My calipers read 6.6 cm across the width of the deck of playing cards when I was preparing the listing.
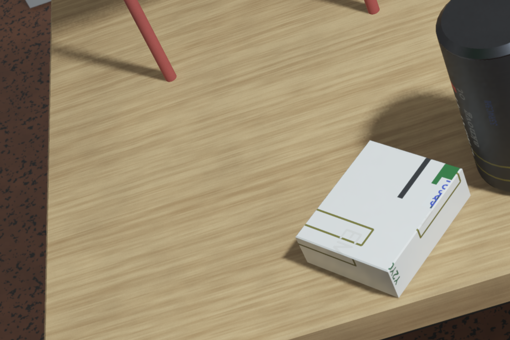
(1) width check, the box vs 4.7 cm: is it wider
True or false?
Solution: true
